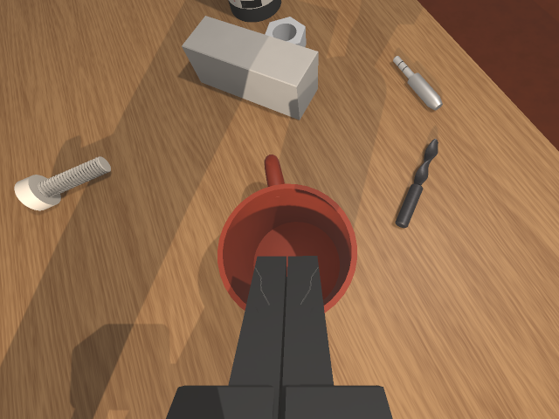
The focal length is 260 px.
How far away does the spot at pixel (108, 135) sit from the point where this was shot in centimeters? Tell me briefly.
About 28.3 cm.
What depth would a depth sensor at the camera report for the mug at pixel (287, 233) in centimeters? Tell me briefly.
22.1 cm, roughly.
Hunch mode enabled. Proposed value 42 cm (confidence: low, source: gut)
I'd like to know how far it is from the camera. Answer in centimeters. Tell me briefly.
Around 22.1 cm.
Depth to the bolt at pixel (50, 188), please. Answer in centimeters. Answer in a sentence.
It's 24.7 cm away.
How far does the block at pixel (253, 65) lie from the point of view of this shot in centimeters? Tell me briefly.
Maybe 22.8 cm.
